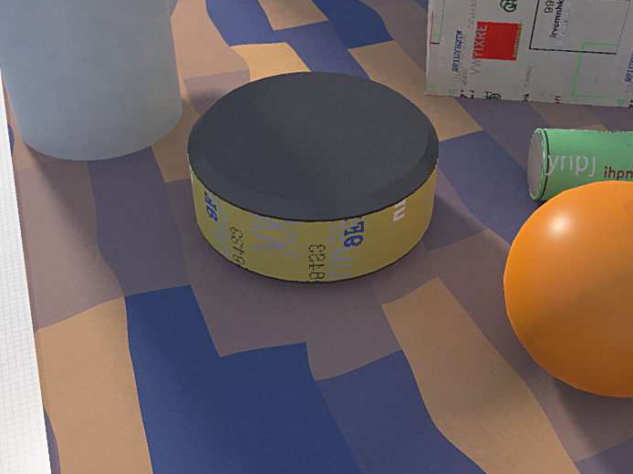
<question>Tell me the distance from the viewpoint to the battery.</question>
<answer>Around 279 millimeters</answer>
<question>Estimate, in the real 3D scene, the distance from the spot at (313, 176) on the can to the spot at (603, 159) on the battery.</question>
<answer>Around 105 millimeters</answer>
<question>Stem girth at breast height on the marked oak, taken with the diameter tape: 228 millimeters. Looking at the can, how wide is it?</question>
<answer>Around 79 millimeters</answer>
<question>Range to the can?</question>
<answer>Around 249 millimeters</answer>
